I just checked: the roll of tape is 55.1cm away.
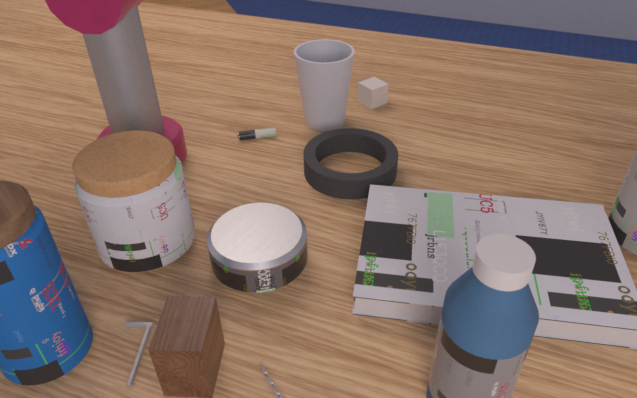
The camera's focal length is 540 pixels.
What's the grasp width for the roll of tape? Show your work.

Depth ~ 55.1 cm, as given
Edge pixels: (303, 163), (397, 163)
Apparent span = 397 - 303 = 94 px
Real span = depth * apparent span / focal length = 55.1 * 94 / 540 = 9.6 cm
